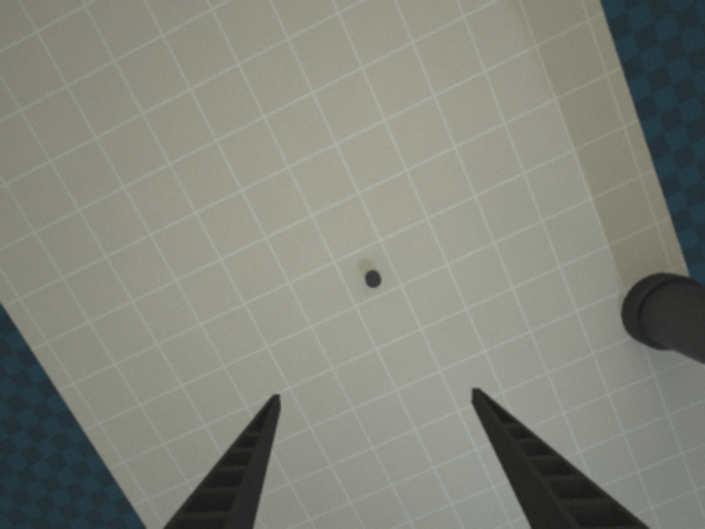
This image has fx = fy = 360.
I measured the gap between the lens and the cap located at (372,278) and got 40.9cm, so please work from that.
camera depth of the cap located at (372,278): 40.9cm
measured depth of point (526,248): 42.1cm
